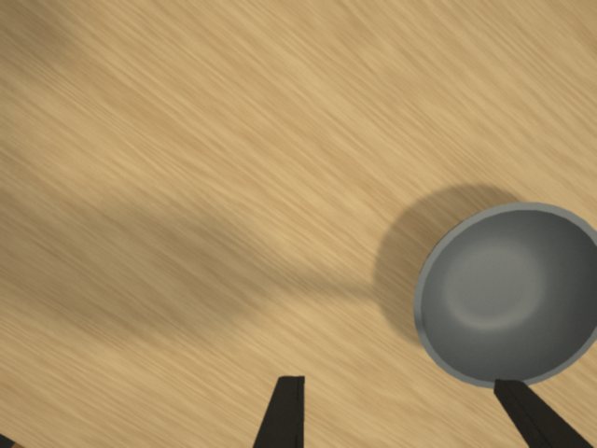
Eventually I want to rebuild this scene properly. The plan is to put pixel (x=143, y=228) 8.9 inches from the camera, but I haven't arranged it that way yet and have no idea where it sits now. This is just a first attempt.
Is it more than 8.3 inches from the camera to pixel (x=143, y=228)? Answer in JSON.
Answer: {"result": false}
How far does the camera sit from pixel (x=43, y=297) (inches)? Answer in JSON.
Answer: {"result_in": 7.2}
